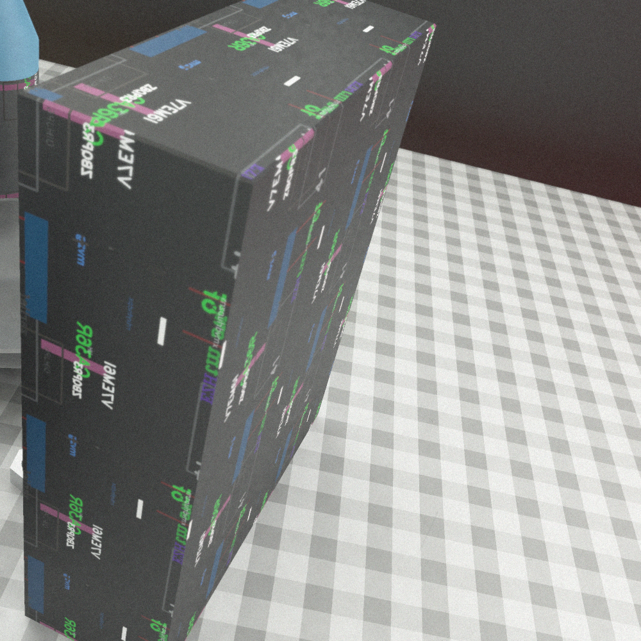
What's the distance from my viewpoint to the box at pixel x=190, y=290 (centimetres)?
18.9 cm
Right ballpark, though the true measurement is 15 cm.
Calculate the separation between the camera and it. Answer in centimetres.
15 cm
